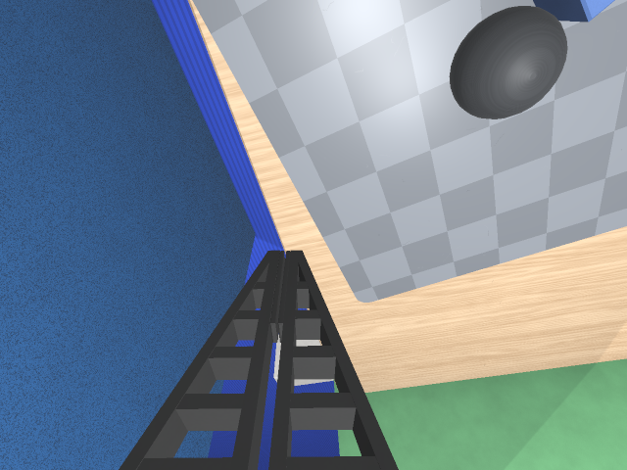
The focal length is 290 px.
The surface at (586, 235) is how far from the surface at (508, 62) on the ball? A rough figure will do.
approximately 27 centimeters

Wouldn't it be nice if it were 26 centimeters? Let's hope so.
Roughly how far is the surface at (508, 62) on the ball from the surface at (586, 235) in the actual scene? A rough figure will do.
approximately 27 centimeters

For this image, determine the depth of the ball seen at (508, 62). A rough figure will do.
approximately 17 centimeters

